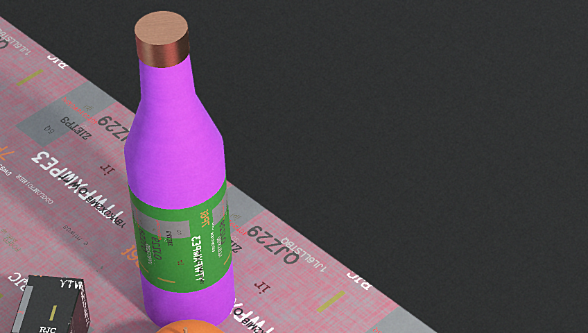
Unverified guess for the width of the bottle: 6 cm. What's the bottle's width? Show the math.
Depth ≈ 104.5 cm
Edges: (127, 173), (224, 165)
Apparent span = √((224 − 127)² + (173 − 165)²) = 97 px
Focal length ≈ 1740 px
Physical span = depth × apparent span ÷ focal length = 104.5 × 97 ÷ 1740 = 5.8 cm
